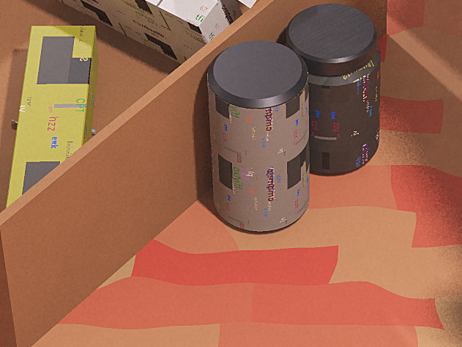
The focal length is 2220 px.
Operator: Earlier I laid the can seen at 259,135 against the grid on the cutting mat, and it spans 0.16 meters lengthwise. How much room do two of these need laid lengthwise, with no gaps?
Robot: 0.32 meters.
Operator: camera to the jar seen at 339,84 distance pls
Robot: 1.8 meters.
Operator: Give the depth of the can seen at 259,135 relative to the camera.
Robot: 1.74 meters.
